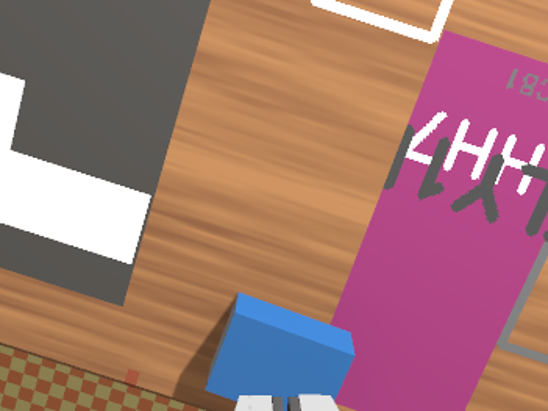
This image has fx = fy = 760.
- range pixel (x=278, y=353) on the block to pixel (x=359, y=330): 26 millimeters
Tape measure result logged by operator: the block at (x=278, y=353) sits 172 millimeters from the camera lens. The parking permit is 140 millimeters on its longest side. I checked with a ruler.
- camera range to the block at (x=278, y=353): 172 millimeters
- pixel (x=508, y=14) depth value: 167 millimeters
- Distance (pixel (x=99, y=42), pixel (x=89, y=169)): 29 millimeters
